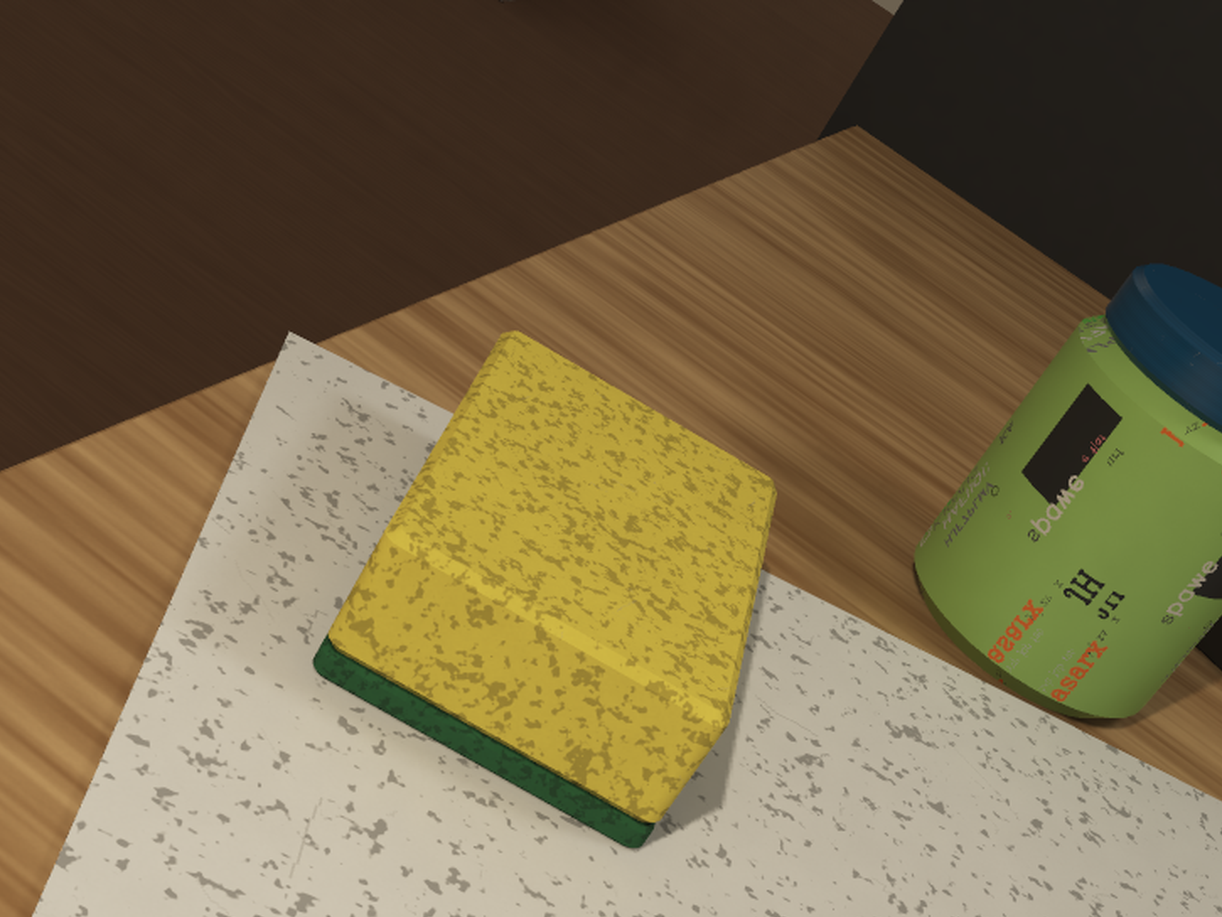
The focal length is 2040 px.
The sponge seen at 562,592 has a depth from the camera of 0.37 metres.
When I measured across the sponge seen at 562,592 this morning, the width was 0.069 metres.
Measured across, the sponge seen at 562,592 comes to 0.069 metres.
